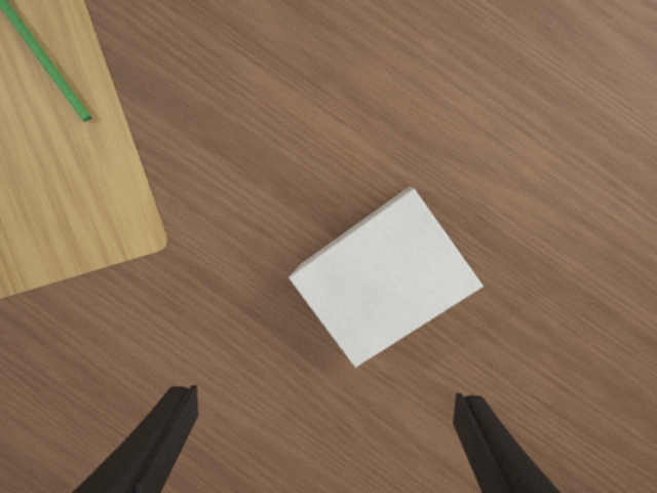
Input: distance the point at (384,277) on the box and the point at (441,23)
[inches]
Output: approximately 6.5 in
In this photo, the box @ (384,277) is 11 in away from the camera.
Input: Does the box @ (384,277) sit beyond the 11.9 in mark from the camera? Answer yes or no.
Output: no
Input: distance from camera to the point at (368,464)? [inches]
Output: approximately 13.7 in
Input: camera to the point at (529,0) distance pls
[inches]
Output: approximately 11 in
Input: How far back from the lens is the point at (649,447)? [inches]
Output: approximately 12.6 in
